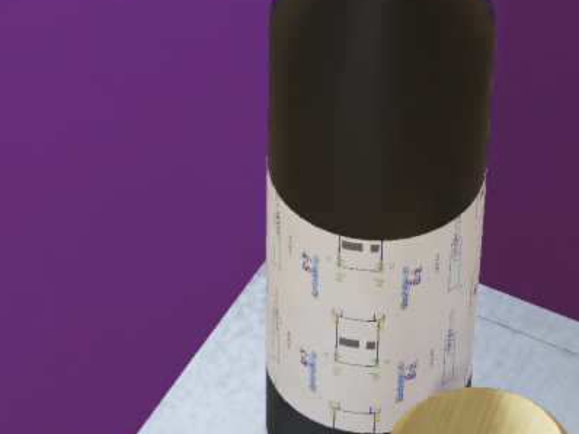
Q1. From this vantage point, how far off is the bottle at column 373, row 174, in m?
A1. 1.4 meters

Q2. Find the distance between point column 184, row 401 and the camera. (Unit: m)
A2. 1.6 meters

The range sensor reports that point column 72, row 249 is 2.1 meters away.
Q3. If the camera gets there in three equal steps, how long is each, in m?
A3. 0.7 meters

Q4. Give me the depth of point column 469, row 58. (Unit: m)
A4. 1.4 meters

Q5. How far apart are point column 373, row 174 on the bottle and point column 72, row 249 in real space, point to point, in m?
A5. 0.7 meters

